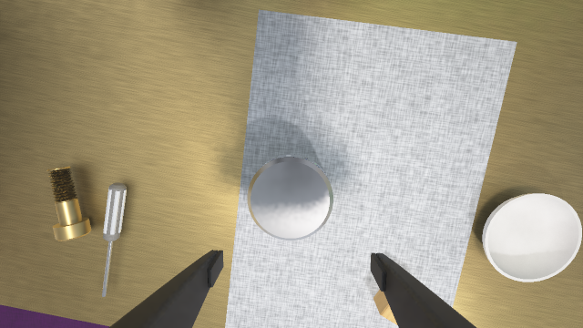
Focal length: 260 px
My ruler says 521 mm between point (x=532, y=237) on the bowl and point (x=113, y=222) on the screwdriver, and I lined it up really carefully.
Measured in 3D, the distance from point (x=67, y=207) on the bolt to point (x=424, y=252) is 448 mm.
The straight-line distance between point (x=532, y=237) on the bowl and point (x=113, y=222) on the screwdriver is 521 mm.
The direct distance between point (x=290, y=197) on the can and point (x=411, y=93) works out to 188 mm.
